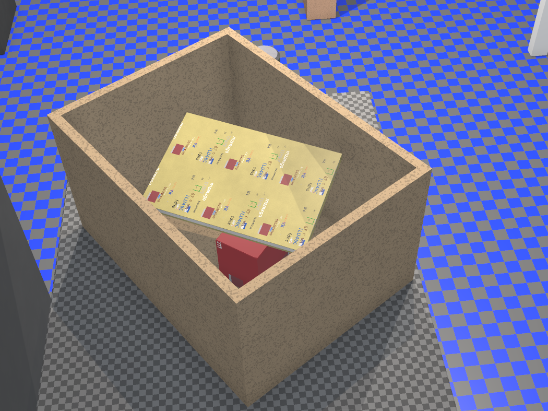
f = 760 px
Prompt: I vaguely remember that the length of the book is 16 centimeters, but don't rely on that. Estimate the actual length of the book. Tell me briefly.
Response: The longest visible dimension of the book is 22.6 centimeters.

